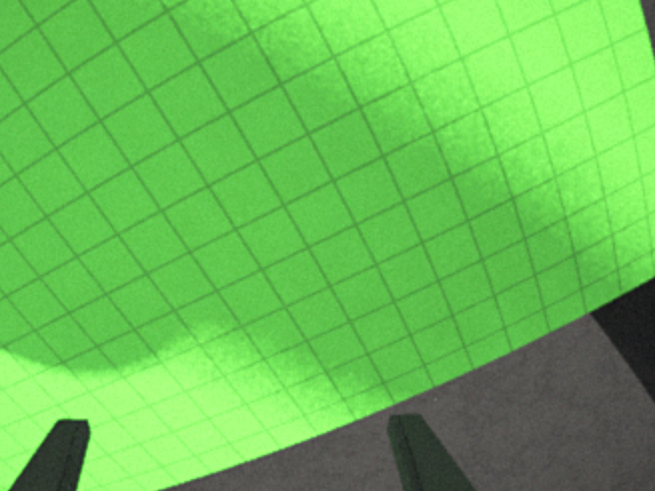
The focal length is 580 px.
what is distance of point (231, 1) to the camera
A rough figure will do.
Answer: Approximately 0.09 metres.
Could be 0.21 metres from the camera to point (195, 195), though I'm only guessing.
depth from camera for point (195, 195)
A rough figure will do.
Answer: Approximately 0.1 metres.
